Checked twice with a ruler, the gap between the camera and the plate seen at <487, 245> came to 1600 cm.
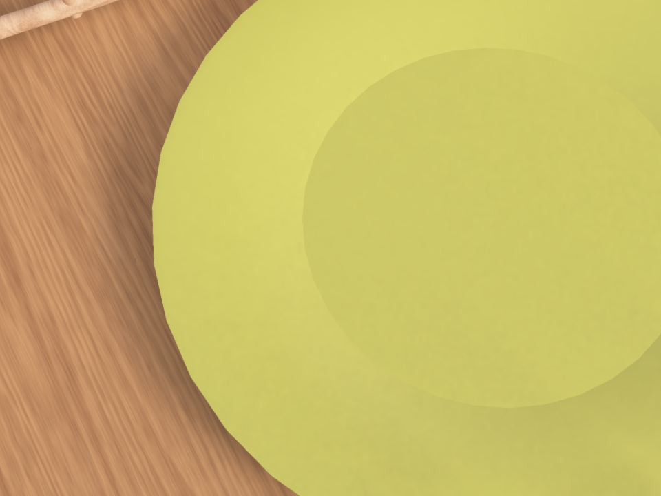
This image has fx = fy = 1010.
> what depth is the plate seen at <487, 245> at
That 1600 cm doesn't fit this picture. I'd estimate 35.3 cm.
